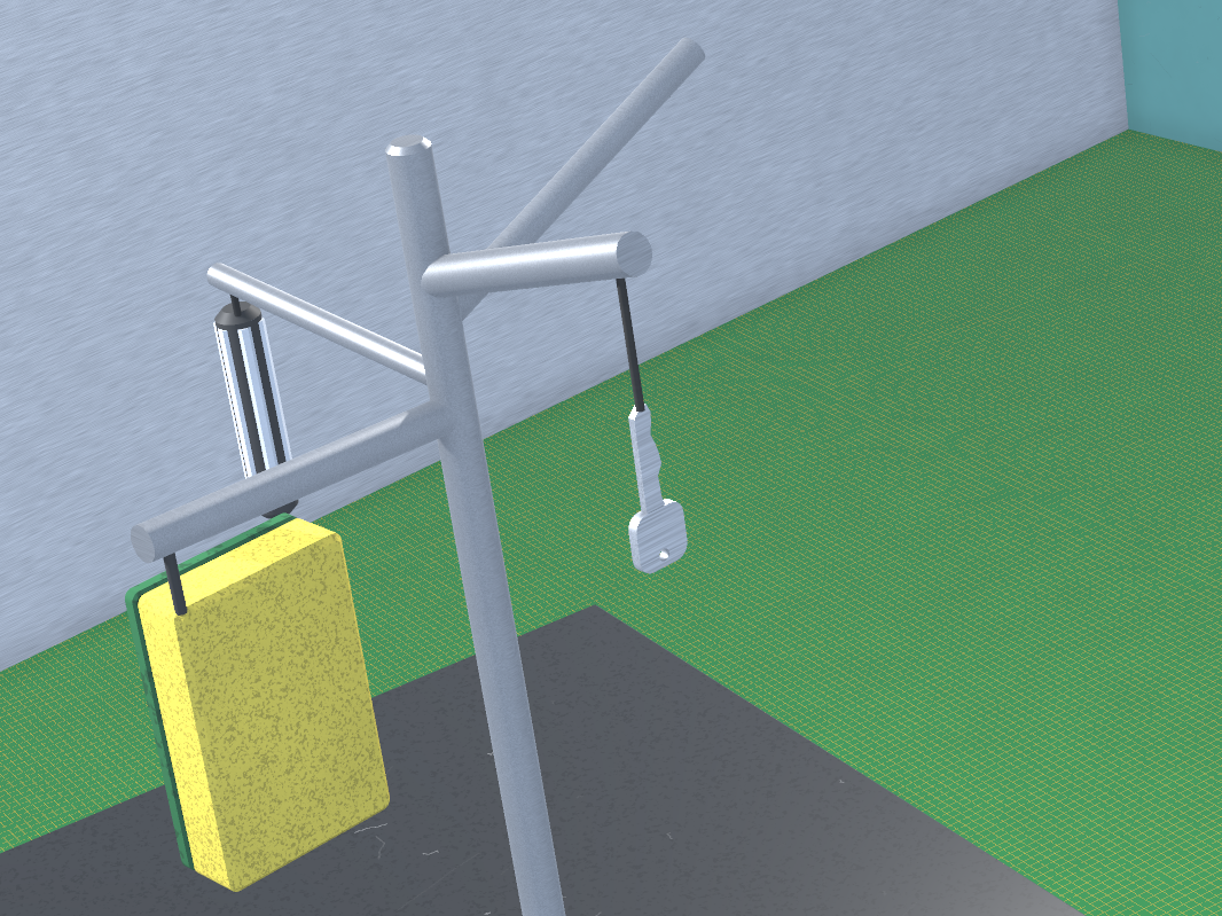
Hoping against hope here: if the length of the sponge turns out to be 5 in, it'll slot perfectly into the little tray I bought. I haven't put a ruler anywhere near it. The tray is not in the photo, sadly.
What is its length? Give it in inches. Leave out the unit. 4
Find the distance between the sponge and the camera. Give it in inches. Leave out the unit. 45
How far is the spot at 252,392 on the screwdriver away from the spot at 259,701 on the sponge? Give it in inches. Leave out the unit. 6
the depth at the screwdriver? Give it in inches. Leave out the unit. 49
